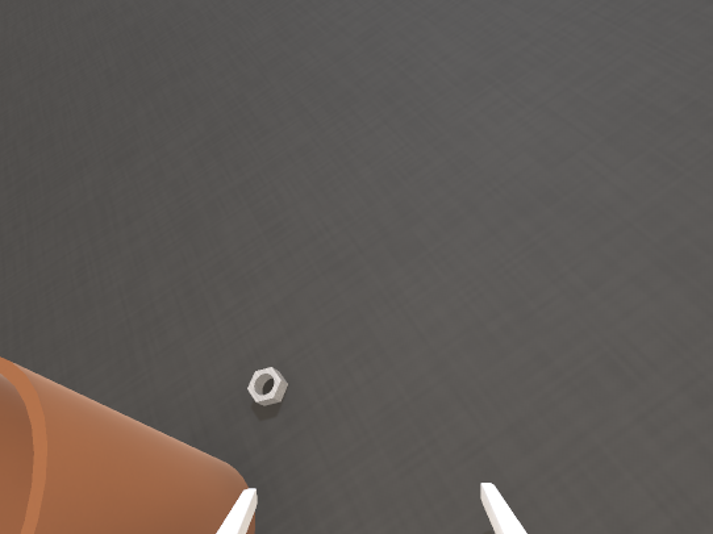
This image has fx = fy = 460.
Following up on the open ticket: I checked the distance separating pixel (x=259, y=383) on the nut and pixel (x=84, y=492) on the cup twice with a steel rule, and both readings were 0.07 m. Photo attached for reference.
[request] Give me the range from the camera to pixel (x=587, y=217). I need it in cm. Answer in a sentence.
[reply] It's 13.2 centimetres away.
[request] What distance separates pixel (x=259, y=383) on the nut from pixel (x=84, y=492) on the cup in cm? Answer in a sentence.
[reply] I'll go with the given 7 centimetres.
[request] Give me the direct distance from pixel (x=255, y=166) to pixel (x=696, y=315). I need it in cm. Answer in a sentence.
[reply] I get 15.7 centimetres.
